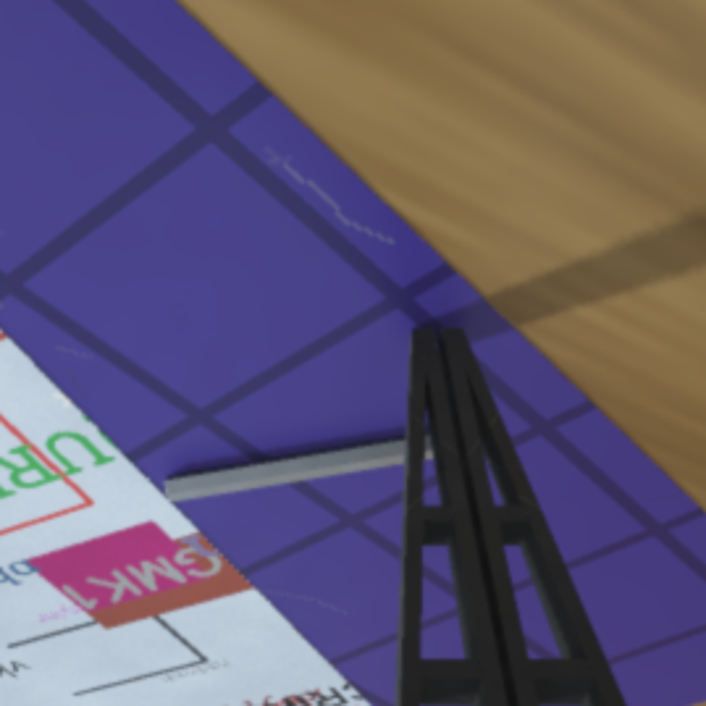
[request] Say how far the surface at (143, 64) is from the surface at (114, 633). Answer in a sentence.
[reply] From the surface at (143, 64) to the surface at (114, 633) it is 12.6 centimeters.
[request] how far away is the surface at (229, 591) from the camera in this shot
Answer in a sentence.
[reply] The depth at the surface at (229, 591) is 18.6 centimeters.
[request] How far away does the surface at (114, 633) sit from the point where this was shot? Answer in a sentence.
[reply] The distance from the camera to the surface at (114, 633) is 19.4 centimeters.
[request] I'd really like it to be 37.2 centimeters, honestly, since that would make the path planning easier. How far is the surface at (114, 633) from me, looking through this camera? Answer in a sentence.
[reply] The surface at (114, 633) is at a depth of 19.4 centimeters.
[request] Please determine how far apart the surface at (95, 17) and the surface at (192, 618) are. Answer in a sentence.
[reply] In the real scene, the surface at (95, 17) and the surface at (192, 618) are separated by 12.5 centimeters, point to point.
